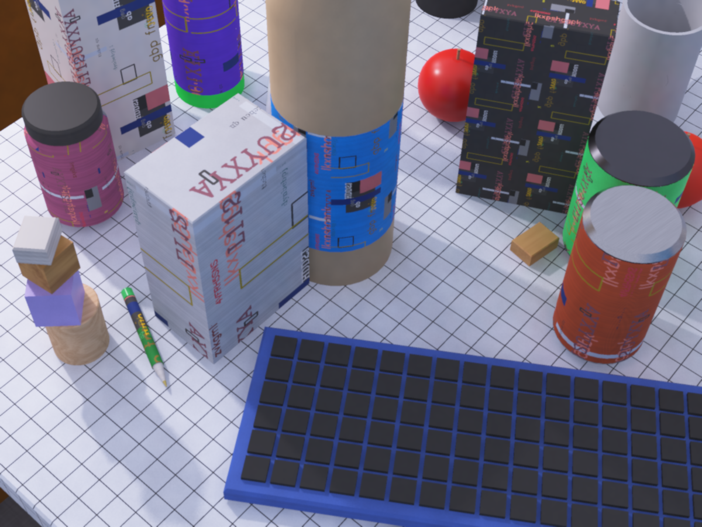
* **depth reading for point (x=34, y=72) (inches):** 45
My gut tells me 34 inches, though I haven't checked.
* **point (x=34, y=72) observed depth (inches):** 45
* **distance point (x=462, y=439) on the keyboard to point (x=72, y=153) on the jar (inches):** 13
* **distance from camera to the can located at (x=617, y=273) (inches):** 26
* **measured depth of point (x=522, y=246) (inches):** 31
